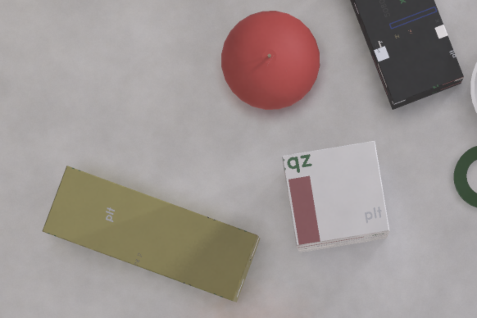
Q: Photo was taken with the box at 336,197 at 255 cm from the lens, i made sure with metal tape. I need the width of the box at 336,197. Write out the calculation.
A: Distance = 255.0 cm (your figure)
Edges: (289, 204), (382, 189)
Apparent size = sqrt((382 - 289)^2 + (204 - 189)^2) = 94 px
Focal length ≈ 3310 px
Physical size = distance * apparent size / focal length = 255.0 * 94 / 3310 = 7.2 cm
